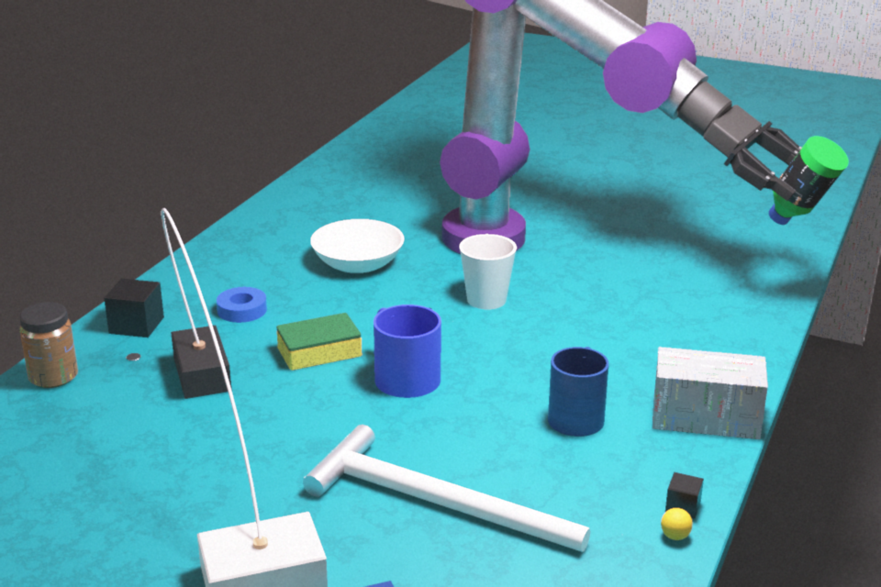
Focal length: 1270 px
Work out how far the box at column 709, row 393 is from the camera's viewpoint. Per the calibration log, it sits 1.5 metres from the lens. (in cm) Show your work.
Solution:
Depth ≈ 150.0 cm (given)
There's nothing to calculate: the depth is 150.0 cm.
